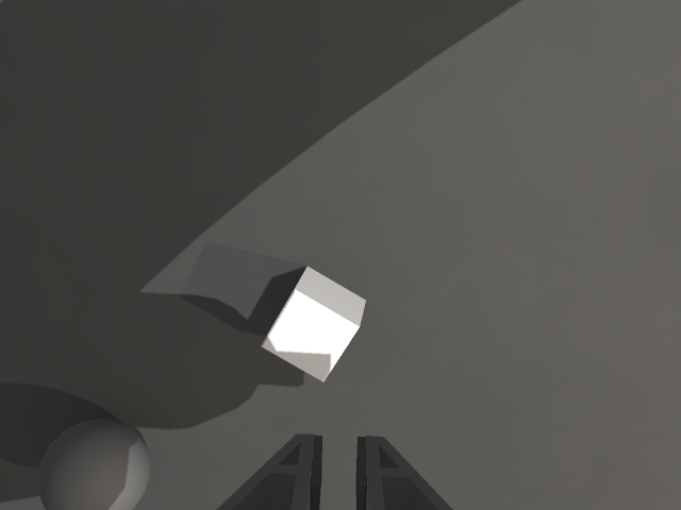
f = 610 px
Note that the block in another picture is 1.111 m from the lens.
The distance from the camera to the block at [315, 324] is 0.211 m.
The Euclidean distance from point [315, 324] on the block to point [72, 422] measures 0.135 m.
